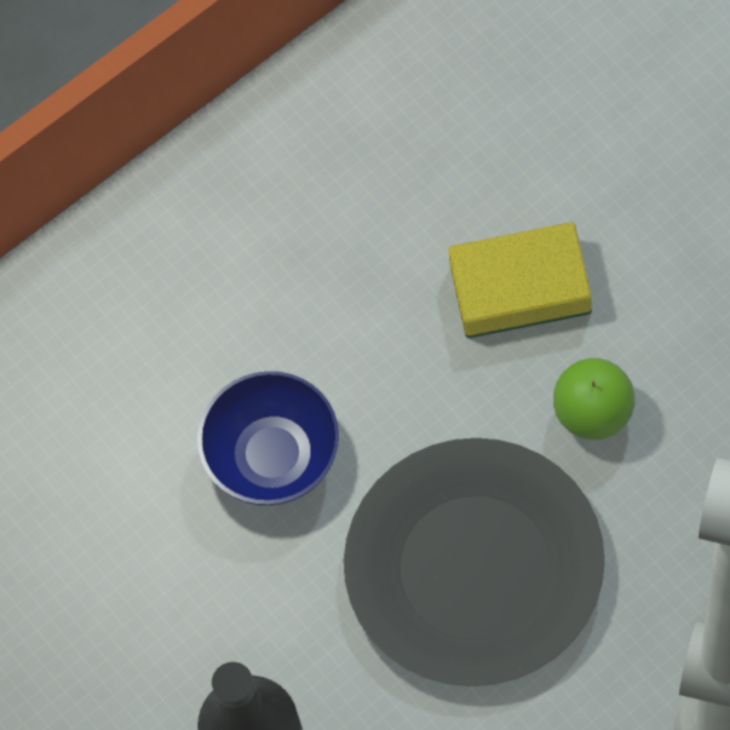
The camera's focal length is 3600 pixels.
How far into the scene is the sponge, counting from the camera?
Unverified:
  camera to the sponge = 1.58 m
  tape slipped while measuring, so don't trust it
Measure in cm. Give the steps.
True span ~ 10.8 cm
Endpoints: (456, 292), (585, 267)
Span in pixels = sqrt((585 - 456)**2 + (292 - 267)**2) = 131 px
Depth = focal length * true span / span in pixels = 3600 * 10.8 / 131 = 296.8 cm
